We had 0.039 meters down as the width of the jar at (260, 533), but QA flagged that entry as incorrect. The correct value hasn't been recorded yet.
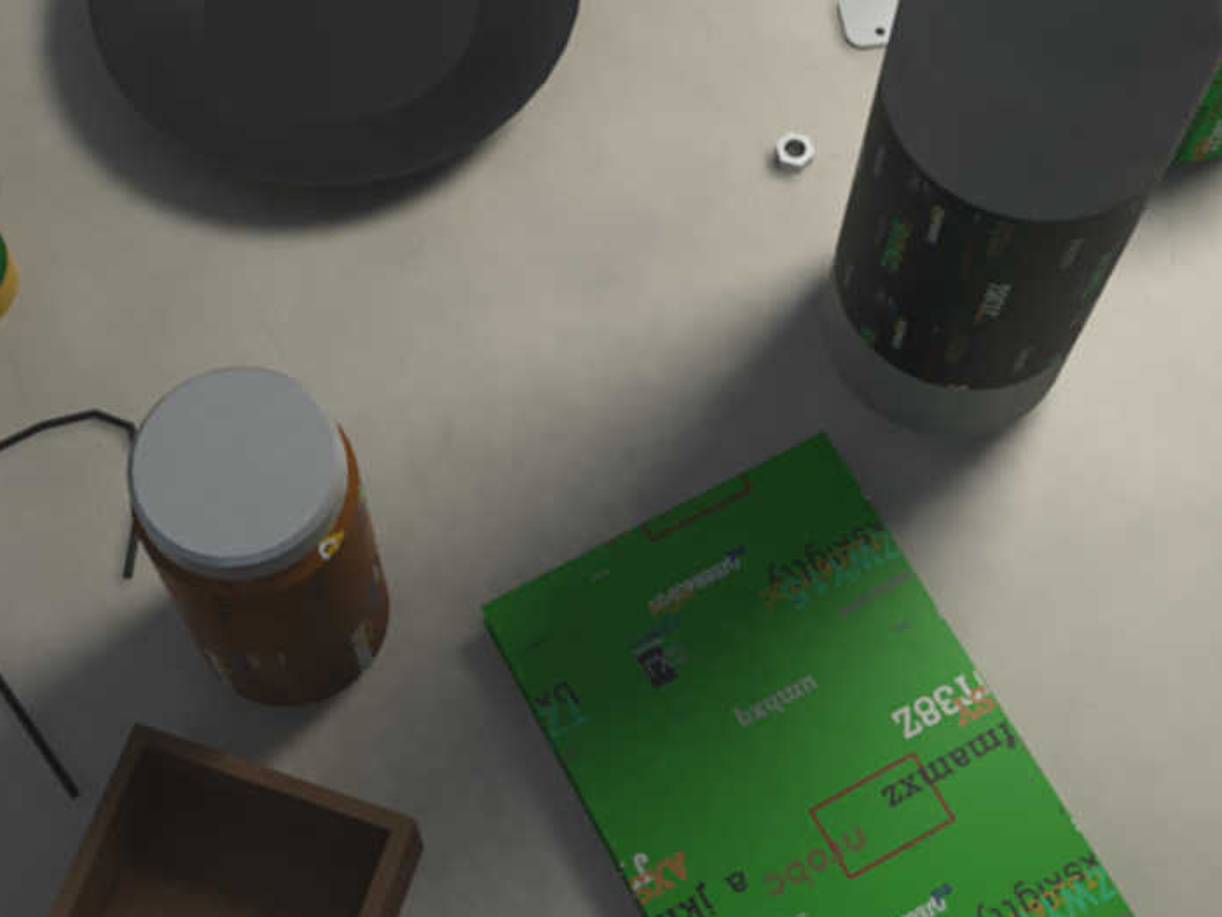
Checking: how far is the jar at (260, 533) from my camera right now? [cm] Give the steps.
Actual size ≈ 6.0 cm
Opposite edges: (165, 585), (361, 487)
Size in pixels = √((361 - 165)² + (585 - 487)²) = 219 px
Focal length ≈ 2040 px
Distance from the camera = focal length × actual size / size in pixels = 2040 × 6.0 / 219 = 55.9 cm
